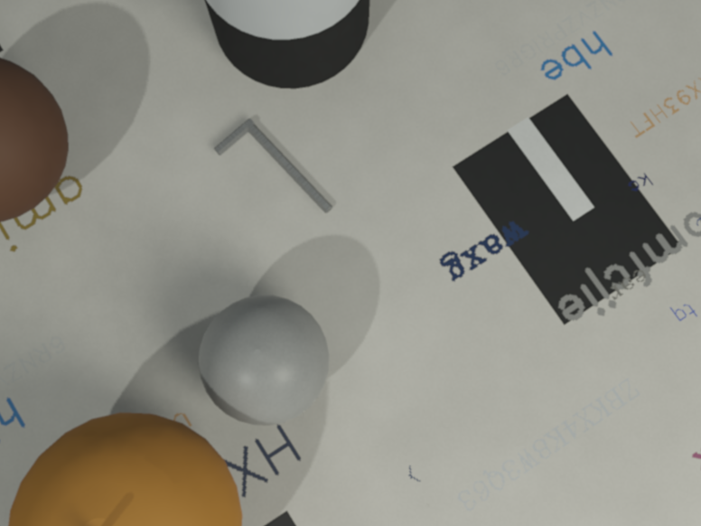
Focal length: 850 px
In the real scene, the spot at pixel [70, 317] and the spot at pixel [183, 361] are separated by 4.4 cm, point to point.
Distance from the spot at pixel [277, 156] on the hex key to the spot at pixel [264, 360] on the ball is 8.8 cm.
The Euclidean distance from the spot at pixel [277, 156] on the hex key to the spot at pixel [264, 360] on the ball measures 8.8 cm.
